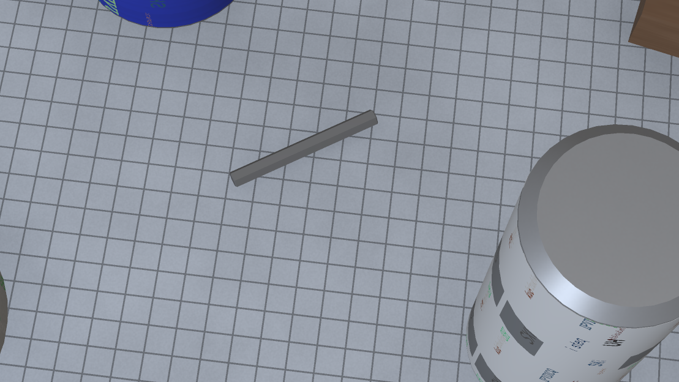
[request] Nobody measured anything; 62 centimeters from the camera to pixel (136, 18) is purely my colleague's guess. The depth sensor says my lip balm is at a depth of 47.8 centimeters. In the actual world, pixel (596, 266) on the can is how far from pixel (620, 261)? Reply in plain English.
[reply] About 0.6 centimeters, straight-line.
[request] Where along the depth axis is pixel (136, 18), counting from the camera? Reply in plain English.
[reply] Its depth is about 48.7 centimeters.
